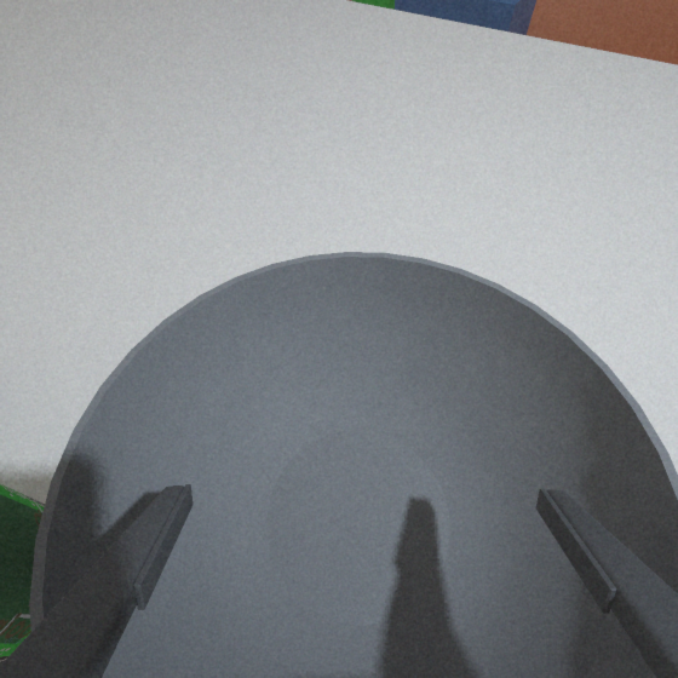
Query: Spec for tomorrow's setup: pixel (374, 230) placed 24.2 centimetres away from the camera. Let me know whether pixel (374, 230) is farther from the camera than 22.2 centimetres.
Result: yes
